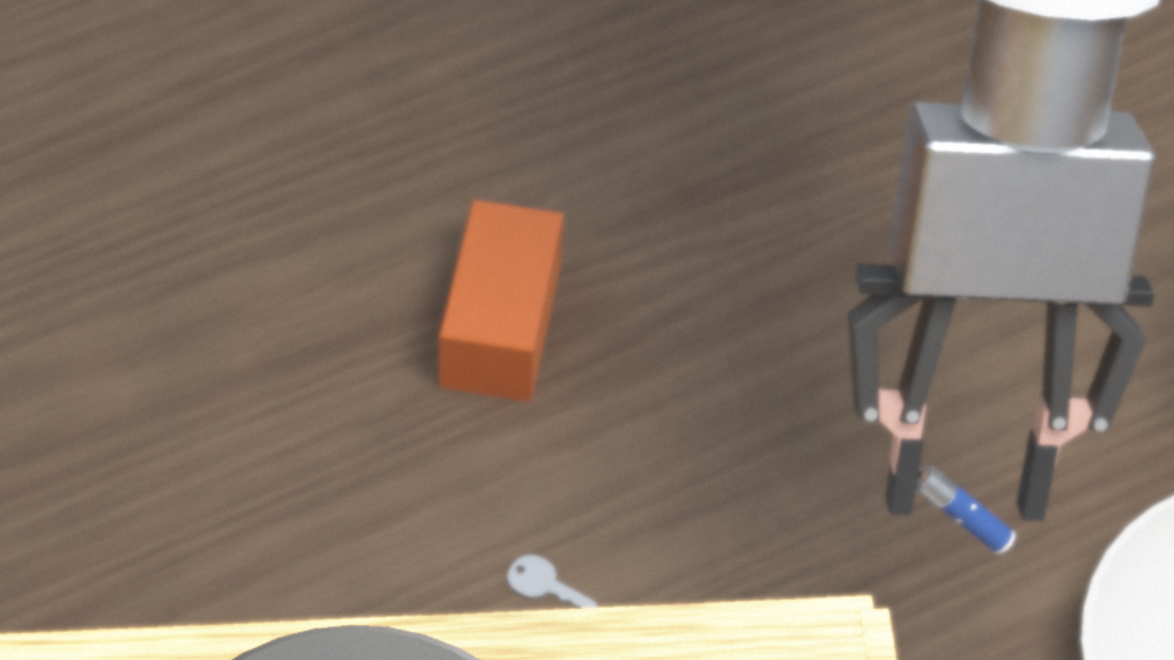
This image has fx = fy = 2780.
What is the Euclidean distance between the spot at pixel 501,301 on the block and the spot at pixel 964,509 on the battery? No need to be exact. around 26 cm
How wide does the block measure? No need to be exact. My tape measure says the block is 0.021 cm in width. I think there's been a mix-up: it looks like 4 cm, not 0.021 cm.
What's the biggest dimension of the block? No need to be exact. around 9 cm
